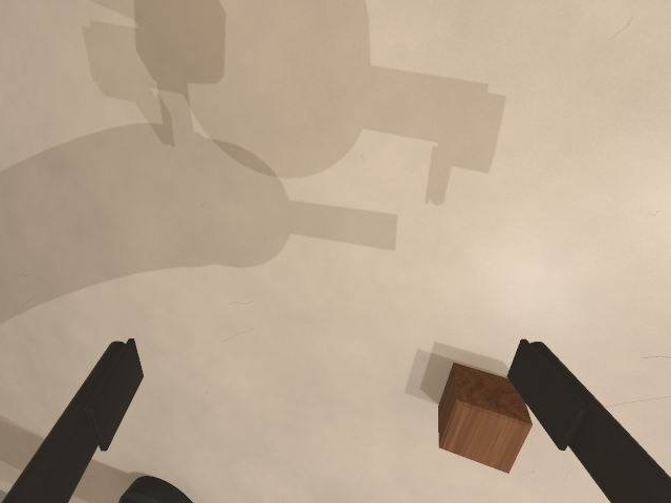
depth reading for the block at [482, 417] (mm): 166
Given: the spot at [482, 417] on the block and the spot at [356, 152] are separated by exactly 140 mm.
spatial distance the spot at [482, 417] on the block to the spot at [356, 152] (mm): 140
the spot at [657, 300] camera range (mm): 169
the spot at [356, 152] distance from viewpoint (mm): 178
